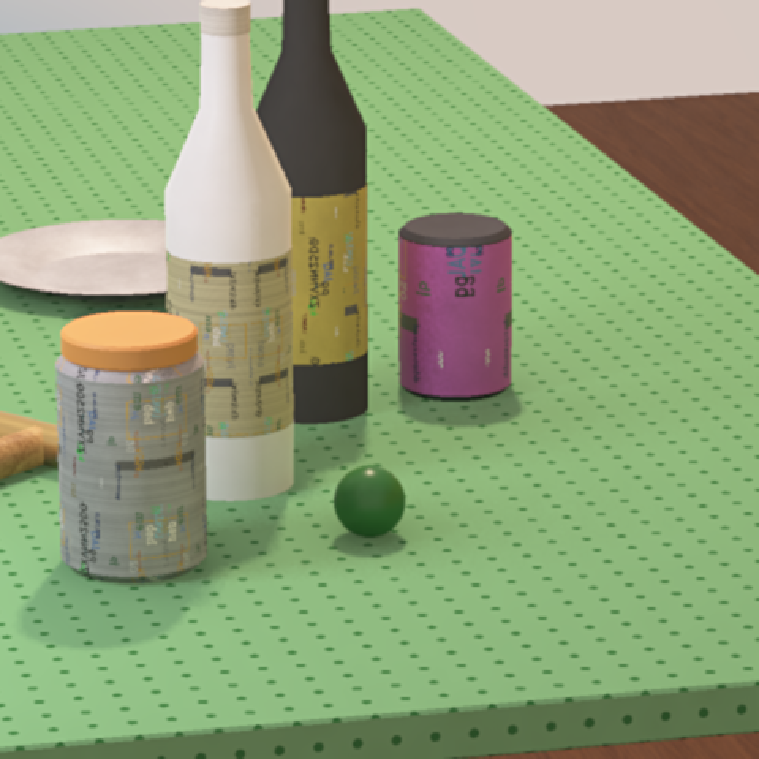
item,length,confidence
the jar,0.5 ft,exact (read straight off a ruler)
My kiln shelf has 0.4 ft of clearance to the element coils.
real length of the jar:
0.5 ft.
